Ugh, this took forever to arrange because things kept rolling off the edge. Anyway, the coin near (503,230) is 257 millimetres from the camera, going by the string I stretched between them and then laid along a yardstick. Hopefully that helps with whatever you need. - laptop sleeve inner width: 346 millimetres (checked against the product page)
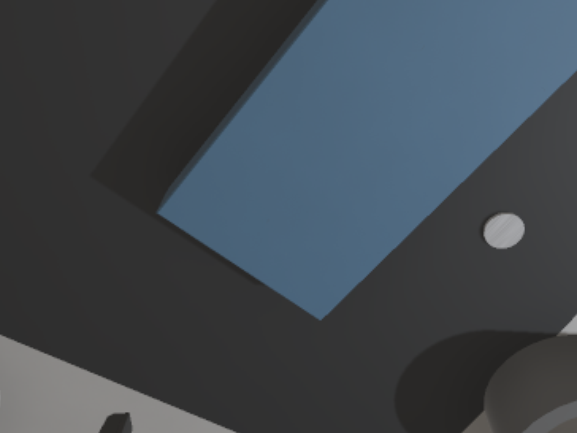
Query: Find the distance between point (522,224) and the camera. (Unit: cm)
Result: The depth is 25.5 cm.
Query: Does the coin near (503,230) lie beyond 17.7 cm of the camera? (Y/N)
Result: Y.
